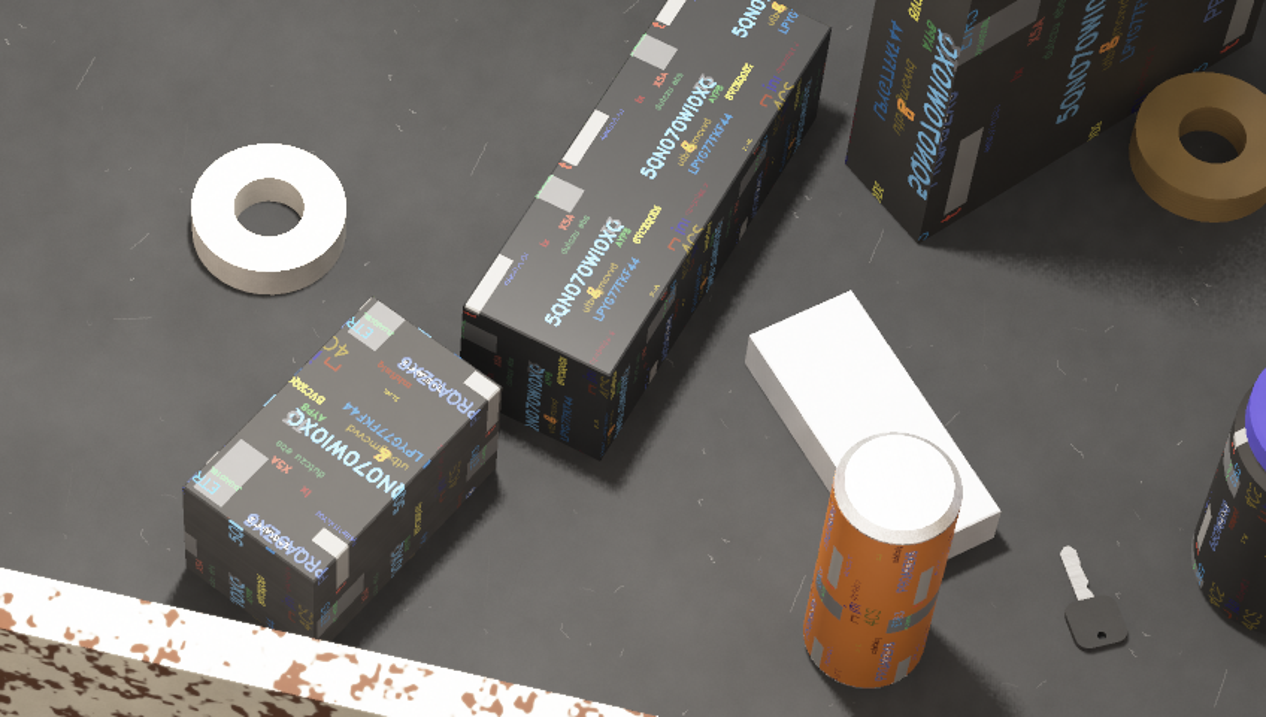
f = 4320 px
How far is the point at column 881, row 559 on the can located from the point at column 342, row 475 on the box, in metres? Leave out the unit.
0.23
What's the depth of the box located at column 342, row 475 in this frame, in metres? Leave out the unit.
1.82
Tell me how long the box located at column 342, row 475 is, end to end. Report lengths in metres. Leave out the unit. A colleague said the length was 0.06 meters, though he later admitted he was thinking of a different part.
0.14
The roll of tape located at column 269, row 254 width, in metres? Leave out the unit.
0.07
